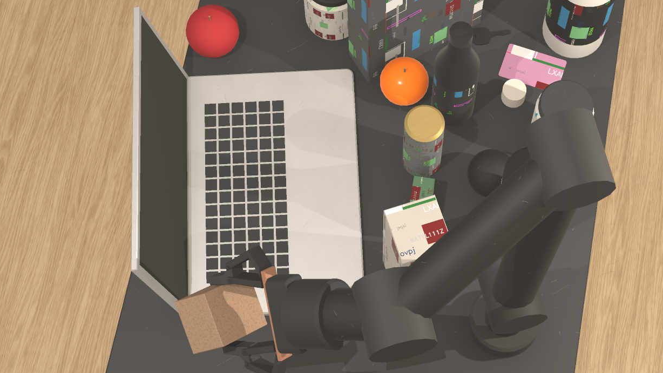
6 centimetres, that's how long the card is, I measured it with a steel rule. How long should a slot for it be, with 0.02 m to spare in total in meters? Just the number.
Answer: 0.08
